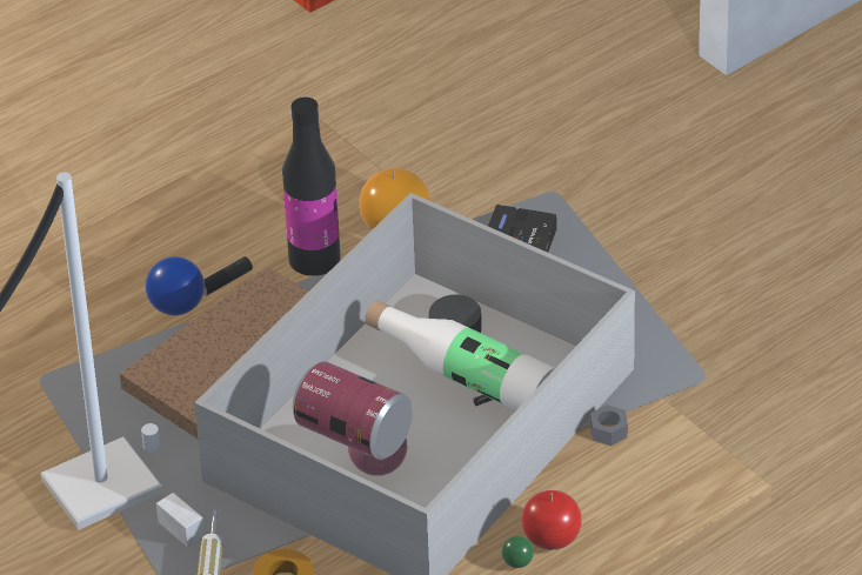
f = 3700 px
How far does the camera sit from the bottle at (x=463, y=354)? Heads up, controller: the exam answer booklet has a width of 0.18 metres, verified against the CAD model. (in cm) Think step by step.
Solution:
True span ≈ 5.8 cm
Endpoints: (444, 375), (466, 327)
Span in pixels = √((466 - 444)² + (375 - 327)²) = 53 px
Depth = focal length · true span / span in pixels = 3700 · 5.8 / 53 = 404.9 cm
